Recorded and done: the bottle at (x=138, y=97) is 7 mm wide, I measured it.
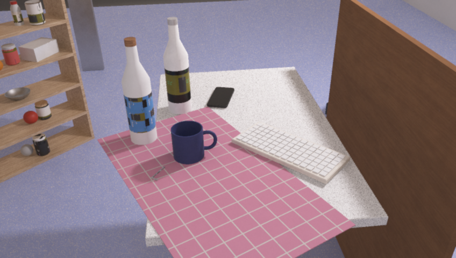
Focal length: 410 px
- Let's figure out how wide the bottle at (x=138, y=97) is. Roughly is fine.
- About 7 cm, going by the photo. Is 7 mm a typo?
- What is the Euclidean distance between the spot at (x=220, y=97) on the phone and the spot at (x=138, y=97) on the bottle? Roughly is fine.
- Around 38 cm
